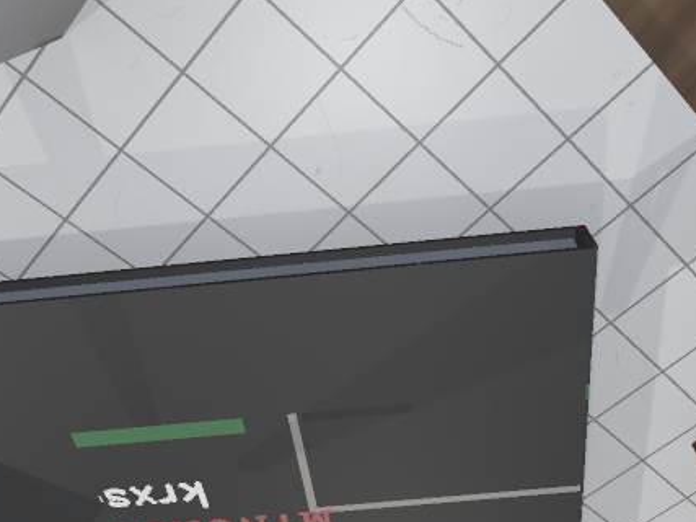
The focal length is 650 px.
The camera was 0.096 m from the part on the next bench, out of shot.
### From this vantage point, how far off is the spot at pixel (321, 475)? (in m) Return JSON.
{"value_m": 0.138}

